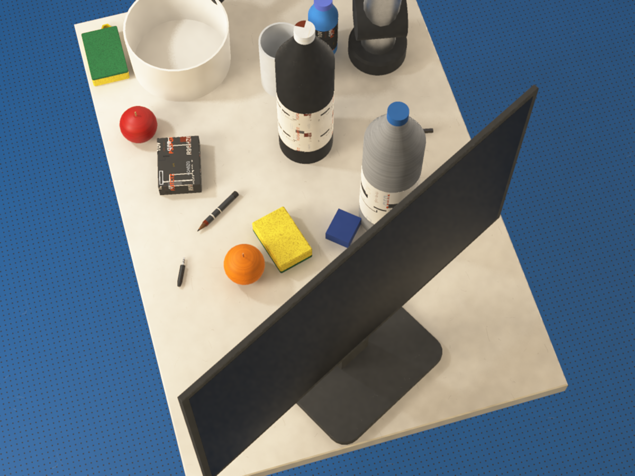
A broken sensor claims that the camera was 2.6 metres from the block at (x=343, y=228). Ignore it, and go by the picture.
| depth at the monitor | 1.6 metres. |
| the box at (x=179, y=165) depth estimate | 1.9 metres. |
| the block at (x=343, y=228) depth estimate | 1.9 metres. |
